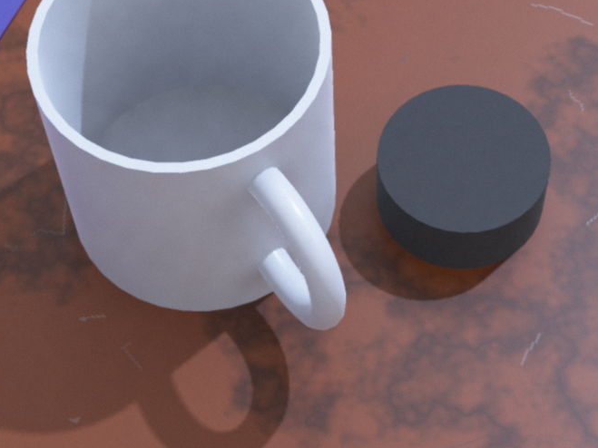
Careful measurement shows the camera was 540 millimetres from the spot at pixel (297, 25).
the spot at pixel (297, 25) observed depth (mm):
540
